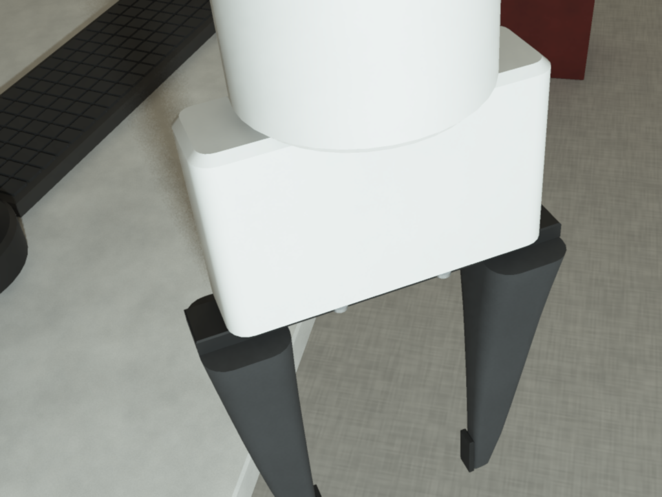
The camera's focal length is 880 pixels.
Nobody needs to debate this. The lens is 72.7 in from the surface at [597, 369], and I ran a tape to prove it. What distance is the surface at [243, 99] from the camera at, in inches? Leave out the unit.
11.6
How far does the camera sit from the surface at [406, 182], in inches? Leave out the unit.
12.9
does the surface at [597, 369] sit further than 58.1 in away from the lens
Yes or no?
Yes.
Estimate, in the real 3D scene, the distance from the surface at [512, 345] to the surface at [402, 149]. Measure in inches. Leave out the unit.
5.7
